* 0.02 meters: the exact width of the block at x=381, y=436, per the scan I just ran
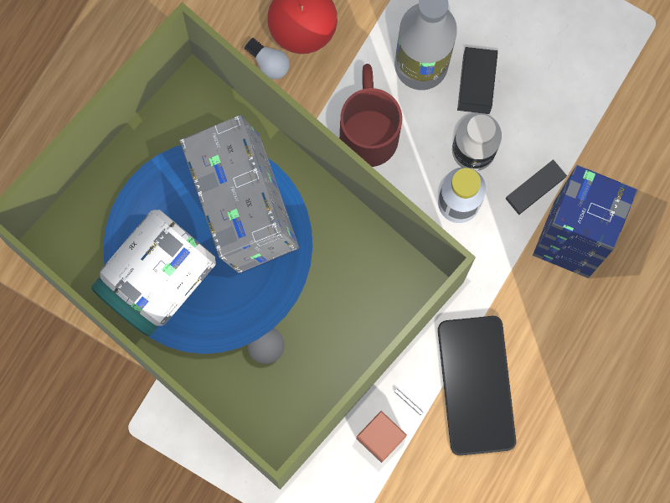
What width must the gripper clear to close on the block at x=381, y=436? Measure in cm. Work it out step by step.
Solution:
Actual span ≈ 2.0 cm (as stated)
There's nothing to calculate: the width is 2.0 cm.
